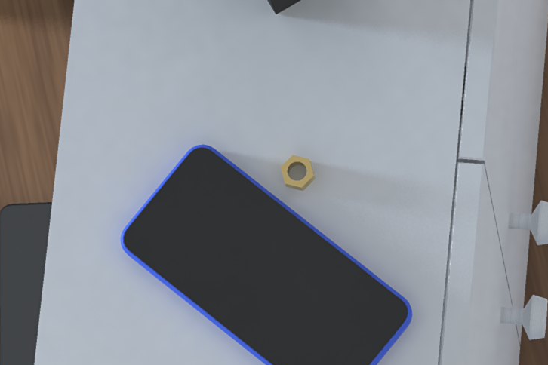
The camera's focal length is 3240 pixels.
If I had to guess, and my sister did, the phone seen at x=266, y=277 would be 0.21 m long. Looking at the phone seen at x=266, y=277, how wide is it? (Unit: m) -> 0.07 m.
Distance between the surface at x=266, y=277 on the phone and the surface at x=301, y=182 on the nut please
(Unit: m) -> 0.05 m.
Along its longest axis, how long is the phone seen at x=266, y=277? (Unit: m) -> 0.15 m.
